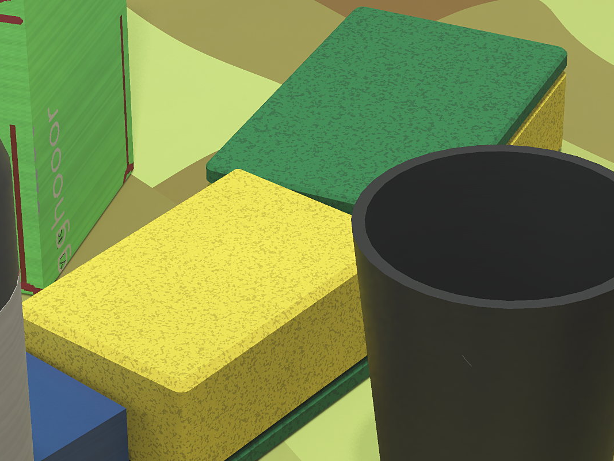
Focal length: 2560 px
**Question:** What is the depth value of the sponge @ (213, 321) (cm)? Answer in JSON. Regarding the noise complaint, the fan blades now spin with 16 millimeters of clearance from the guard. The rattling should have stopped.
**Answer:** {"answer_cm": 62.6}

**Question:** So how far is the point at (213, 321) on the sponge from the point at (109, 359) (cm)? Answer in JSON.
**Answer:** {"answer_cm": 2.8}

